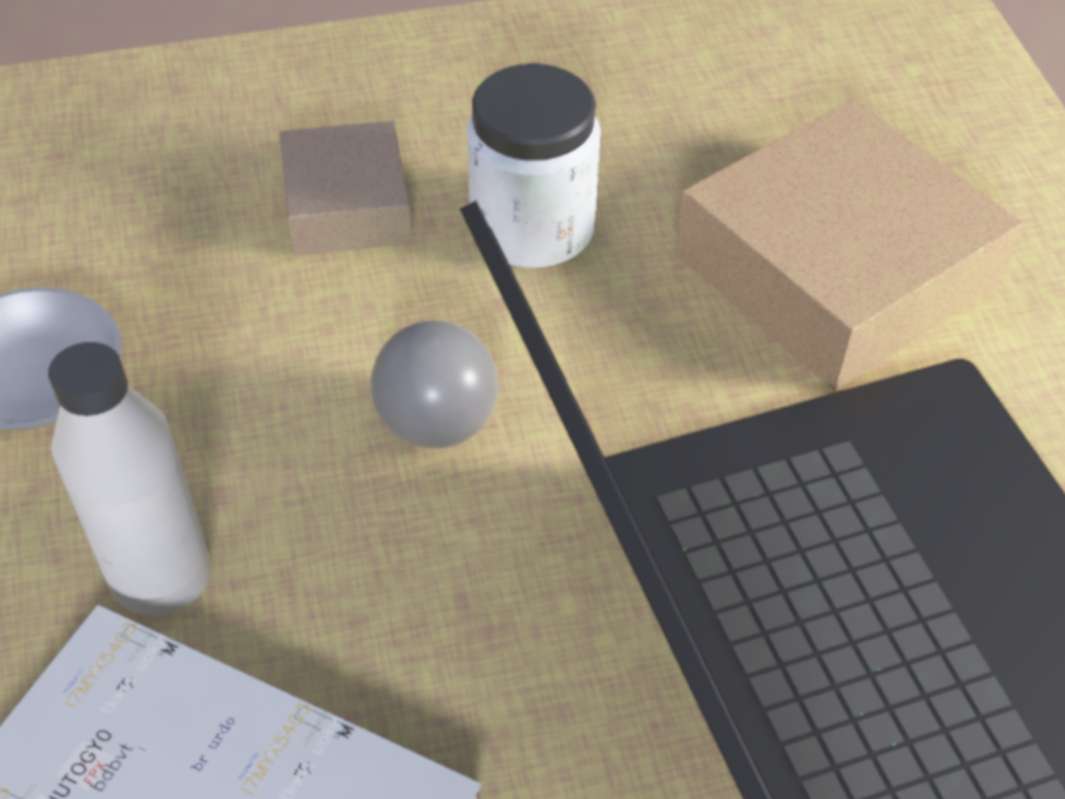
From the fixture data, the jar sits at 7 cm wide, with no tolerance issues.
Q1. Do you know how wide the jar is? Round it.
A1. 7 cm

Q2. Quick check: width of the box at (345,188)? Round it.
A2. about 7 cm

